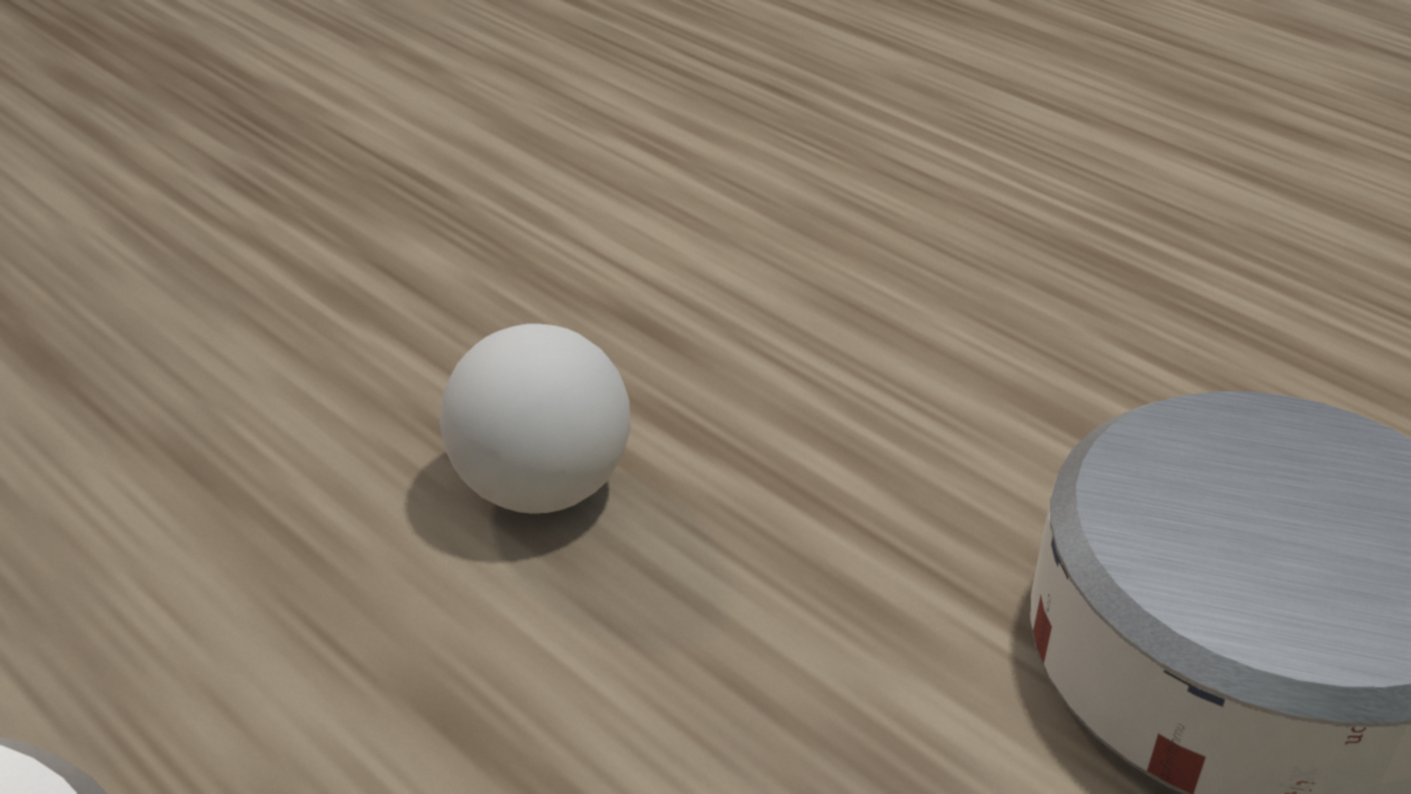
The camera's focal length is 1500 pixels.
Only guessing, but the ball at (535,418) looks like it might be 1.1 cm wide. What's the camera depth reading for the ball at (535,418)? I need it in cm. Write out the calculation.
Real size ~ 3.9 cm
Edges: (468, 485), (602, 351)
Apparent size = sqrt((602 - 468)**2 + (485 - 351)**2) = 190 px
Distance from the camera = focal length * real size / apparent size = 1500 * 3.9 / 190 = 30.8 cm
